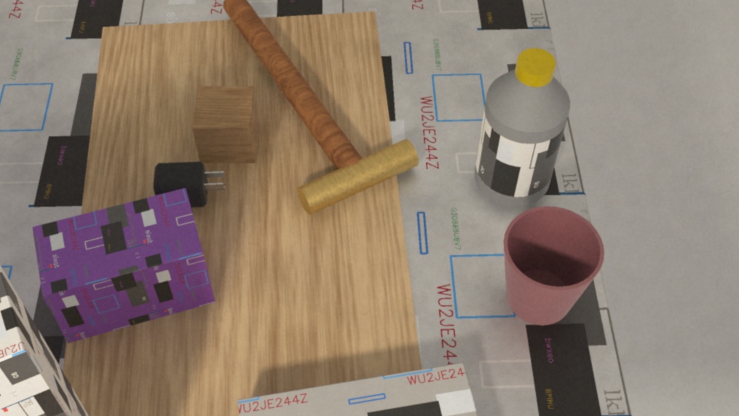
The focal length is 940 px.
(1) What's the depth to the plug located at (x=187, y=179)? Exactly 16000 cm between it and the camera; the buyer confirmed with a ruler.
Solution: 16000 cm can't be right. It looks like about 80.5 cm.
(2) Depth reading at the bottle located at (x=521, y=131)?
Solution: 75.3 cm
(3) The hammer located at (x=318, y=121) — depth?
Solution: 85.9 cm
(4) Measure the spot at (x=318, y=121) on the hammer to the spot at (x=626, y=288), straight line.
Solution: 115.3 cm
